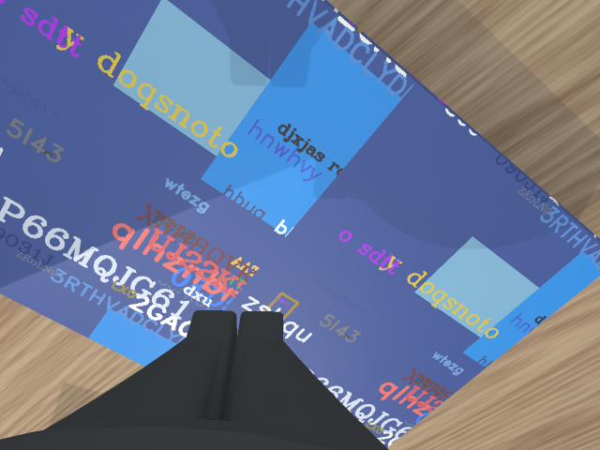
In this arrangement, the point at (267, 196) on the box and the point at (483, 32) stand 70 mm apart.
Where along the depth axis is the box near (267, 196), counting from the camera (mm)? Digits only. 111
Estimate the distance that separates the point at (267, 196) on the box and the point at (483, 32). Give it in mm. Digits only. 70
